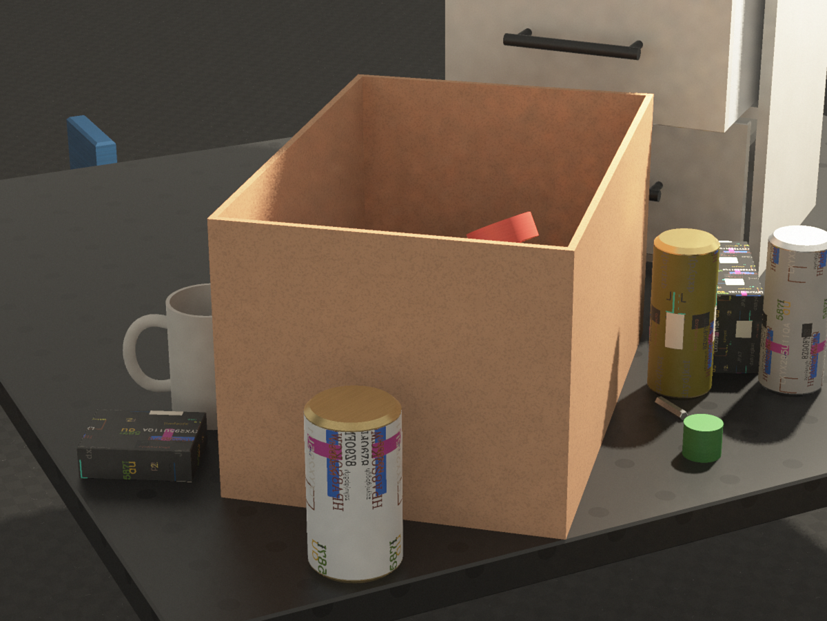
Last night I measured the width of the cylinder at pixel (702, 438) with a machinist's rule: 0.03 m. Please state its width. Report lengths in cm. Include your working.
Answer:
True span: about 3.0 cm, as given
No estimate is needed, so the answer is 3.0 cm.
